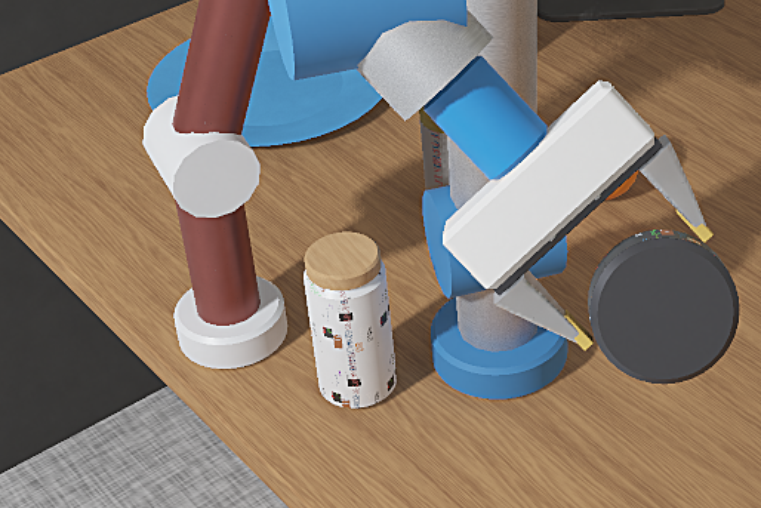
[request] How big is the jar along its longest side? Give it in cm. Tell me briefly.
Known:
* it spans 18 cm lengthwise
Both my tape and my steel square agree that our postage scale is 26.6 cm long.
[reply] The longest visible dimension of the jar is 18 cm.
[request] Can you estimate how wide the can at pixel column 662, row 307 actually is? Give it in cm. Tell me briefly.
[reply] The can at pixel column 662, row 307 measures 10.2 cm across.
